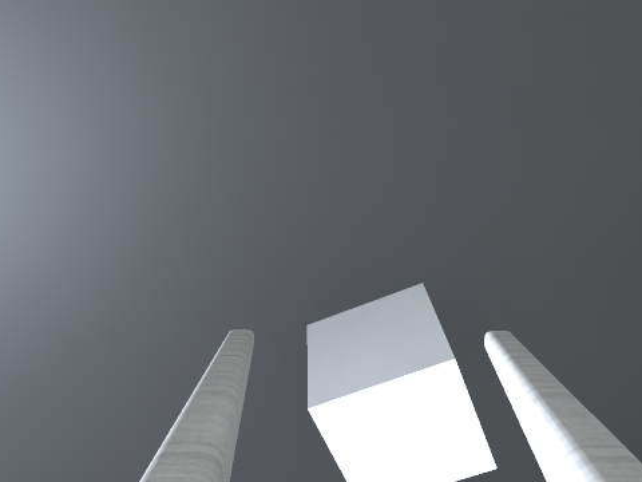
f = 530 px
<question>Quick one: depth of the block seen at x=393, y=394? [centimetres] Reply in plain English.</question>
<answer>12.8 cm from the camera.</answer>
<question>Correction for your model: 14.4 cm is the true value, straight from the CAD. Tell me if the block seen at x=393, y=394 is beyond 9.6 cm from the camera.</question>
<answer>yes</answer>
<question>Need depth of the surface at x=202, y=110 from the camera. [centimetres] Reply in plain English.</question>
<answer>The camera is 15.4 cm from the surface at x=202, y=110.</answer>
